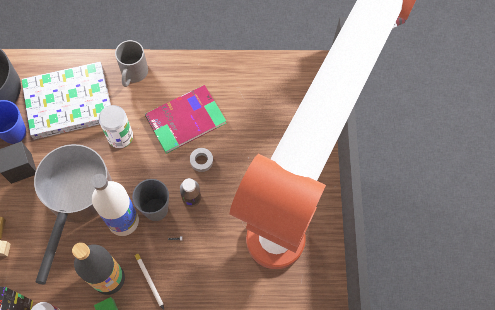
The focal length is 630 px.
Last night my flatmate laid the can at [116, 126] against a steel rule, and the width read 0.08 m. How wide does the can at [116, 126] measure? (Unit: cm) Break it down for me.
Physical size ≈ 8.0 cm (given)
No estimate is needed, so the answer is 8.0 cm.
